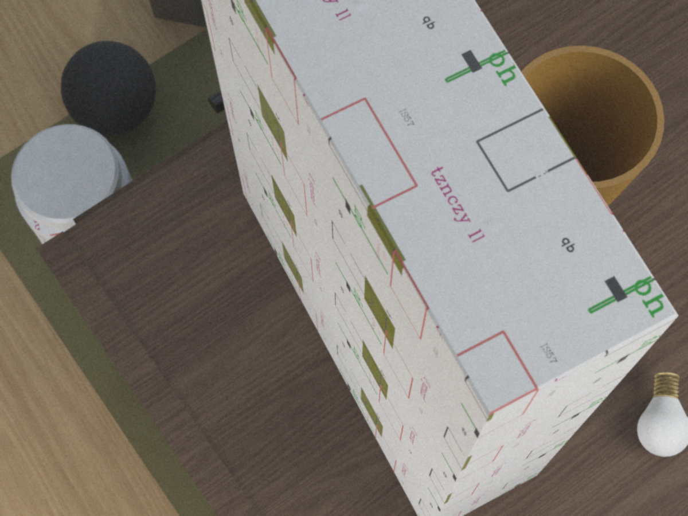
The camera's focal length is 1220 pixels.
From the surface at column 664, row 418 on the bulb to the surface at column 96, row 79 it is 44.8cm.
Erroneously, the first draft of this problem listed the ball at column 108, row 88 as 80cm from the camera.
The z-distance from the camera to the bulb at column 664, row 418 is 56.4cm.
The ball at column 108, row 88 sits 81.9cm from the camera.
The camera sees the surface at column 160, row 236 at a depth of 62cm.
